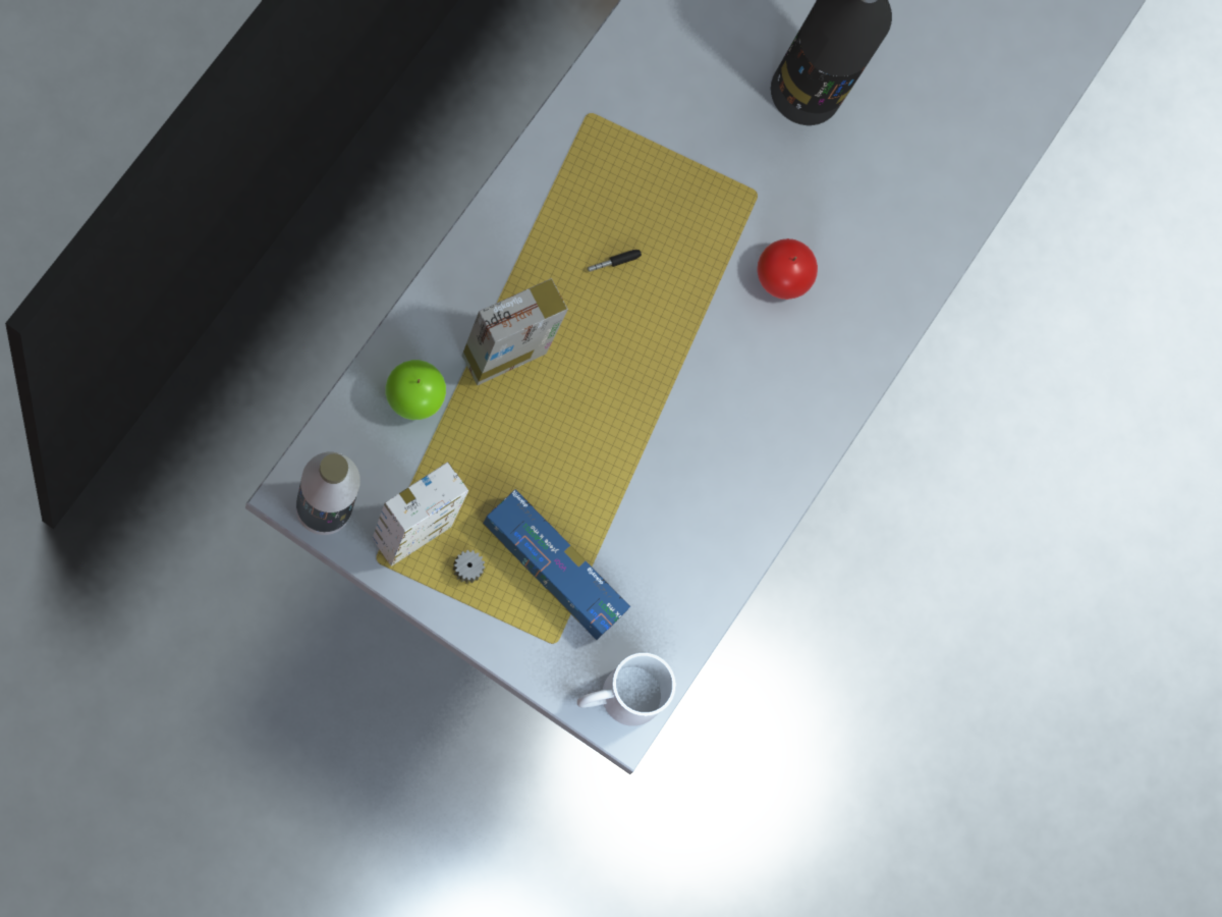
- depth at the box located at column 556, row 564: 299 cm
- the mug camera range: 301 cm
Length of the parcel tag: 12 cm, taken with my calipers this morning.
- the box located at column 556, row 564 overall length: 18 cm
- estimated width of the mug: 8 cm
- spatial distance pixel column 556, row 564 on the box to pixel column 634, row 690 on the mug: 17 cm
